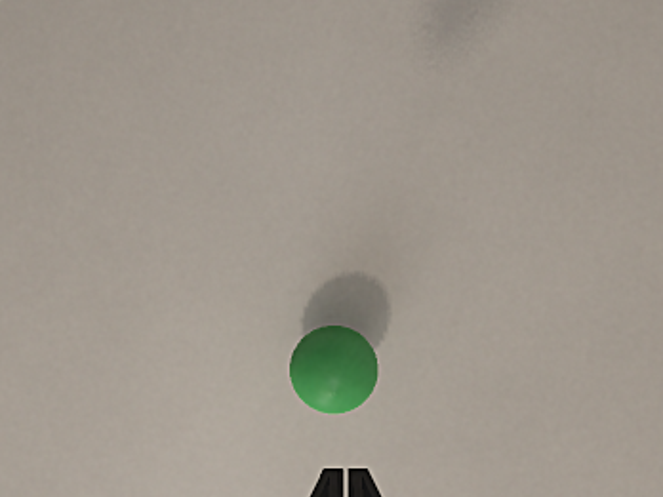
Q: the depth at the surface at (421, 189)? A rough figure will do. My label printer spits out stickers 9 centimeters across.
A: about 19 centimeters
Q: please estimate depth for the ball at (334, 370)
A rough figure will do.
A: about 18 centimeters
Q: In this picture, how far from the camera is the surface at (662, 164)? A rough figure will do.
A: about 18 centimeters
